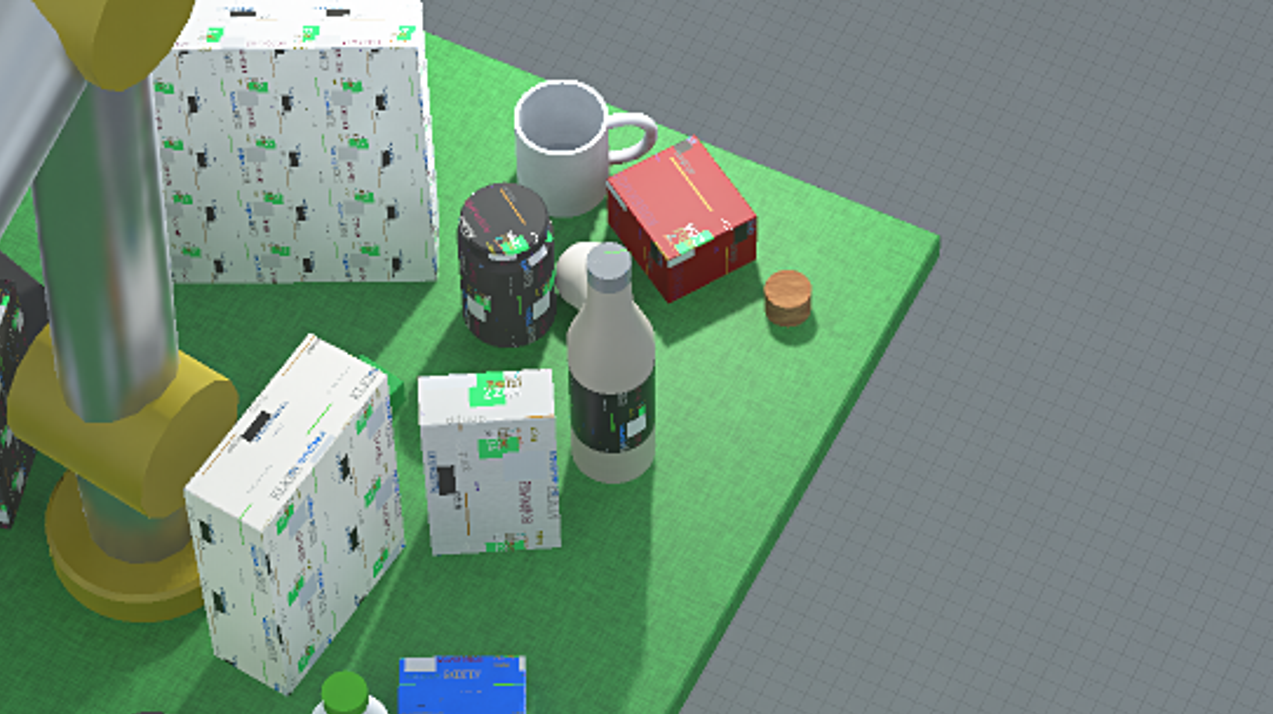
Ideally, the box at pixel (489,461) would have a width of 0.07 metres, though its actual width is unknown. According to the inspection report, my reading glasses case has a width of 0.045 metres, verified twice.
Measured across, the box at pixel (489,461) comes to 0.09 metres.
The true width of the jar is 0.07 metres.
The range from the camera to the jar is 3.05 metres.
